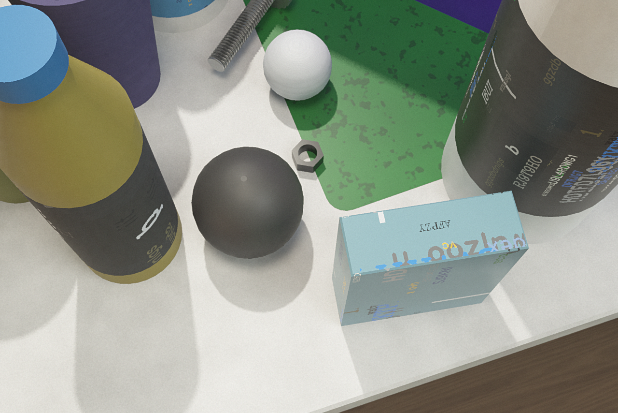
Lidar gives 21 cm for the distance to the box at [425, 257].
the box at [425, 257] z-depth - 21 cm
